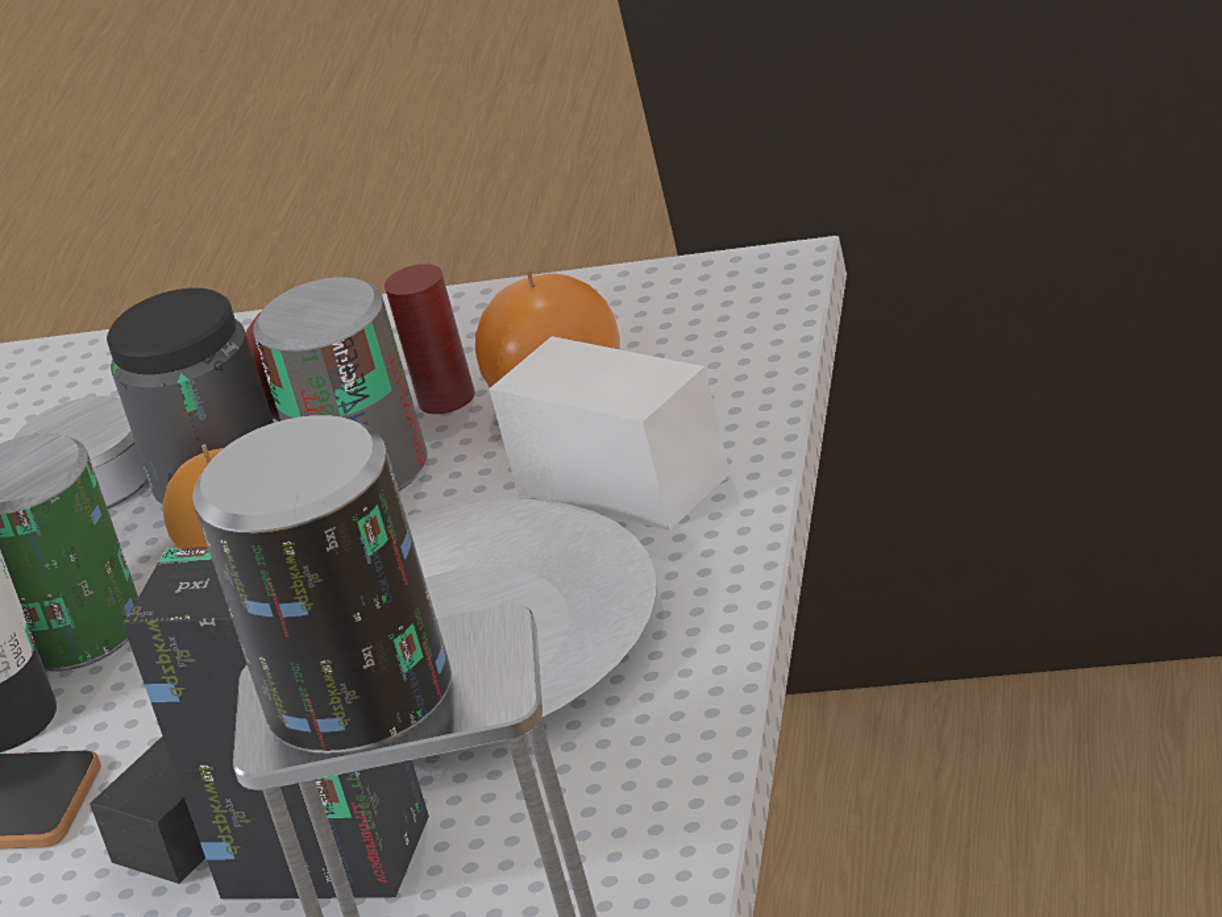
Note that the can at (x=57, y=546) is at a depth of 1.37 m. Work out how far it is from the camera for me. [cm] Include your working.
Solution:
Distance = 137.0 cm (given)
Answer: 137.0 cm
